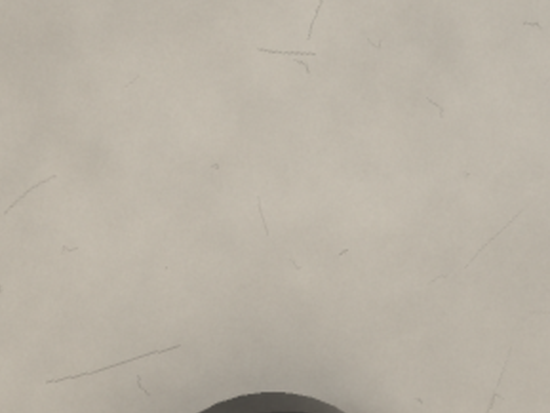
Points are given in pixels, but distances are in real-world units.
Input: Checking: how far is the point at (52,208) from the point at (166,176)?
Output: 43 mm
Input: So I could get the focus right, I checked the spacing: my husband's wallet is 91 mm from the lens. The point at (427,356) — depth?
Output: 243 mm
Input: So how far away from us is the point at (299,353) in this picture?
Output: 234 mm
